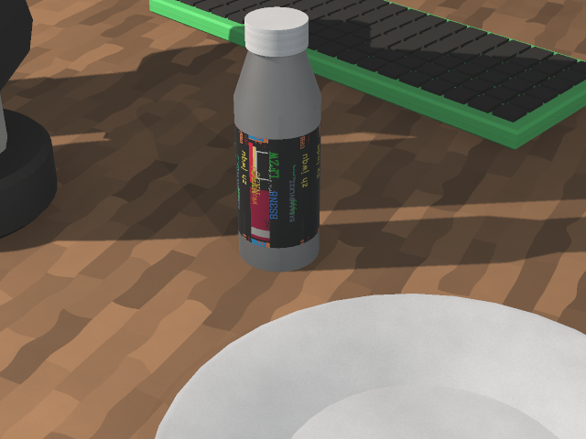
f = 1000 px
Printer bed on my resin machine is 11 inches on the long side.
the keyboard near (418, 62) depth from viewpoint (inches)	28
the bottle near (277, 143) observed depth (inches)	19
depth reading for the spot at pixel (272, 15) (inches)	19
